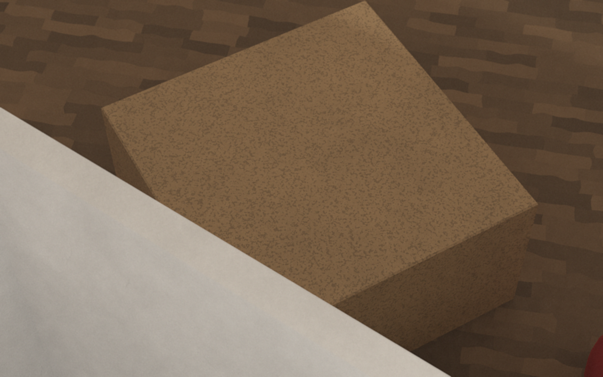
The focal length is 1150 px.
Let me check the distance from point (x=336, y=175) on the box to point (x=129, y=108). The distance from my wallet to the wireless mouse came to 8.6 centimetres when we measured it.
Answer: 10.3 centimetres
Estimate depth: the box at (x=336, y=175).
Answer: 50.8 centimetres
